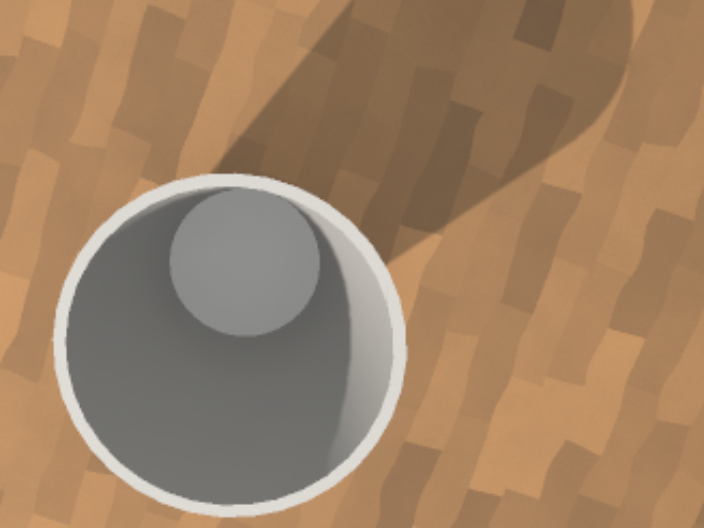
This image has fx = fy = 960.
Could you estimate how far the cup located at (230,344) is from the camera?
Approximately 13 inches.

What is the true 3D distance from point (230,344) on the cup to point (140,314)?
My estimate is 2 inches.

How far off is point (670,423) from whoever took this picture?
Roughly 14 inches.

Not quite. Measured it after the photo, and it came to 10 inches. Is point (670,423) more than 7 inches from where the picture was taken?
yep

